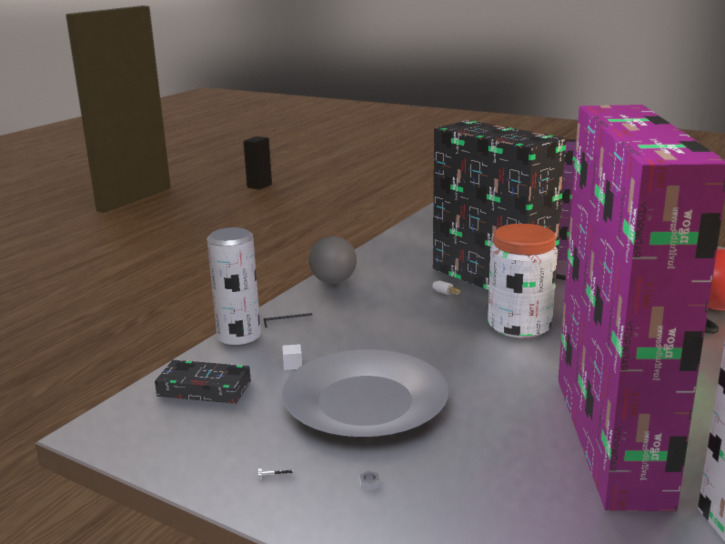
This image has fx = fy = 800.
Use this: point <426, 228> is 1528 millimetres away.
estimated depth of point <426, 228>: 1528 millimetres
